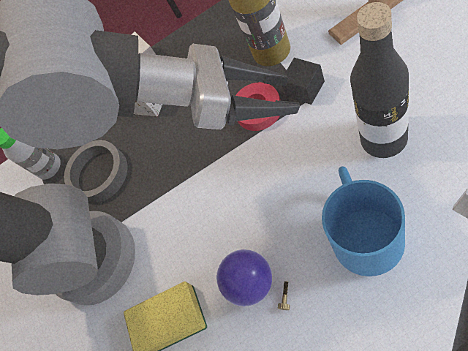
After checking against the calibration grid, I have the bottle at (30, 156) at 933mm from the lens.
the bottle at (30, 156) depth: 933mm
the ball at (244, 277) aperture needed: 82mm
